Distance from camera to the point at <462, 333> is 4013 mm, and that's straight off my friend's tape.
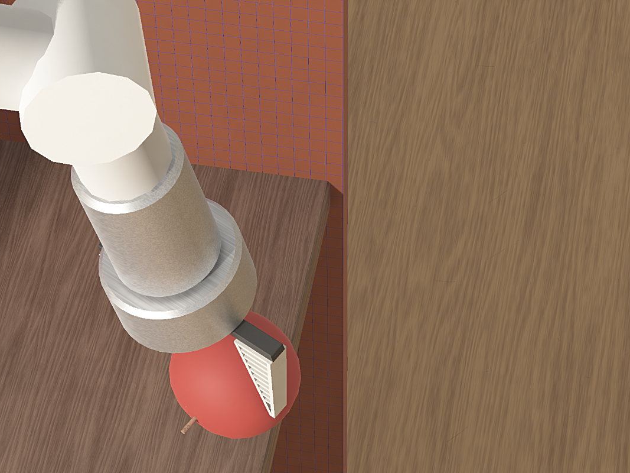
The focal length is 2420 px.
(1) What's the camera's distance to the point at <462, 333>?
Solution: 4013 mm
